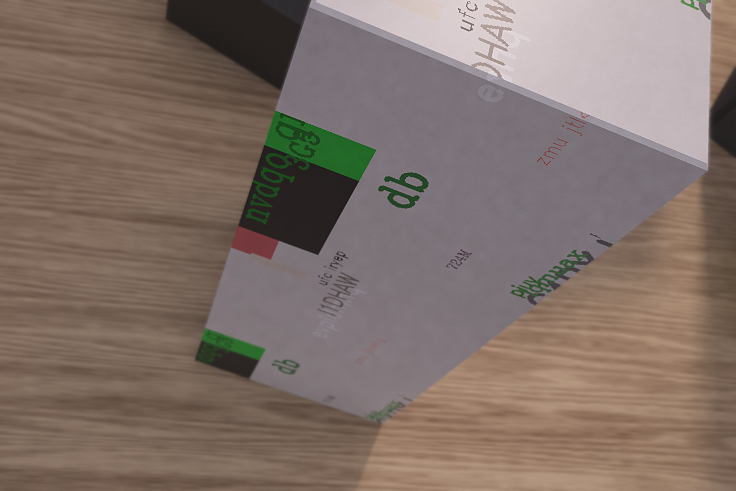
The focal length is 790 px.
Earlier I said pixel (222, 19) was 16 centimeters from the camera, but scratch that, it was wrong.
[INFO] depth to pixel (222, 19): 33 centimeters
